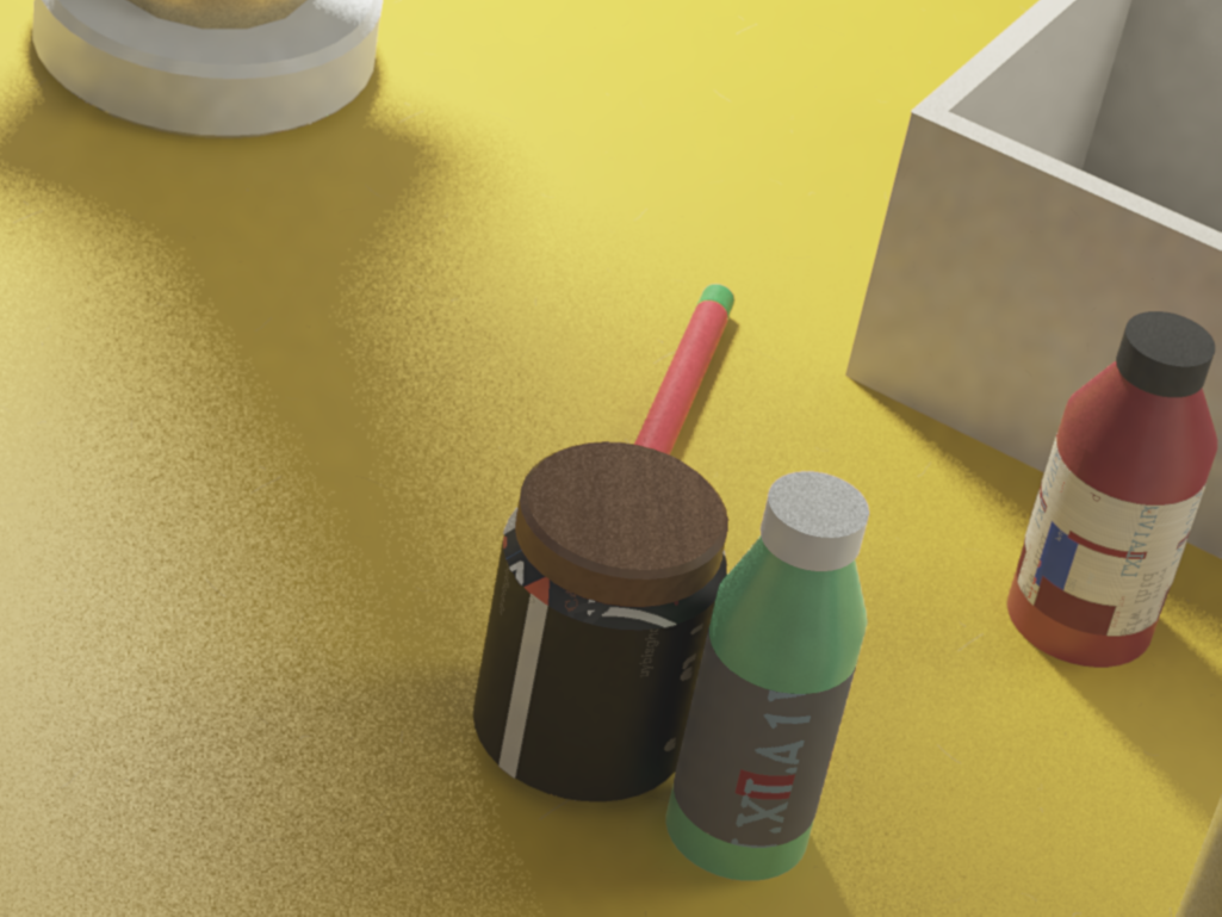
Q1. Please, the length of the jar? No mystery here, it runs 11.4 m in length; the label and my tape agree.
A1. Roughly 11.4 cm. The 11.4 m figure must have the wrong number or unit.

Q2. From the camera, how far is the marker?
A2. Estimated at 120.1 cm.

